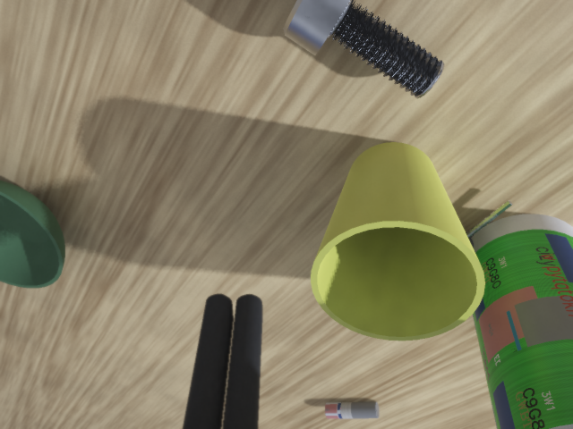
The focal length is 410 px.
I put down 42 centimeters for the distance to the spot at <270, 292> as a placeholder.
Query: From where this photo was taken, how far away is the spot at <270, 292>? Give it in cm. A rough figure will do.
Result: About 33 centimeters
